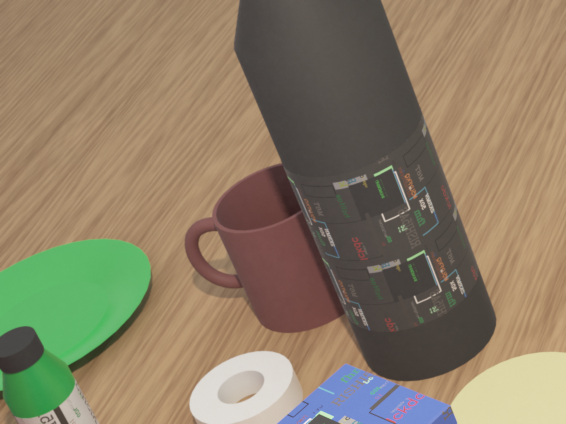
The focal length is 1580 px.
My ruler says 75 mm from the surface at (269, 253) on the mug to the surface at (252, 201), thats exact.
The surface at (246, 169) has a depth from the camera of 1291 mm.
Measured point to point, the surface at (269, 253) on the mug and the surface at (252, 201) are 75 mm apart.
